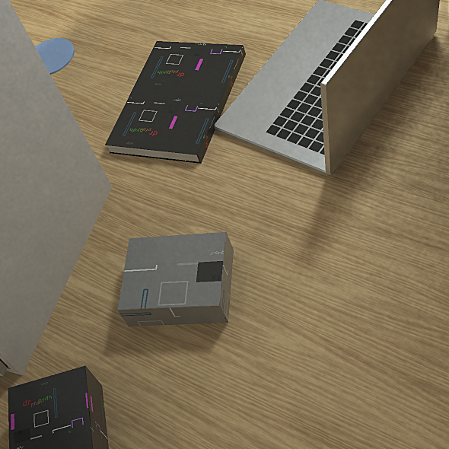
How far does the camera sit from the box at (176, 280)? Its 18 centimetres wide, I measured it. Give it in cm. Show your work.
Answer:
Real size = 18.0 cm (from the question)
Endpoints: (122, 281), (230, 277)
Apparent size = sqrt((230 - 122)**2 + (281 - 277)**2) = 108 px
Focal length ~ 800 px
Distance = focal length * real size / apparent size = 800 * 18.0 / 108 = 133.3 cm
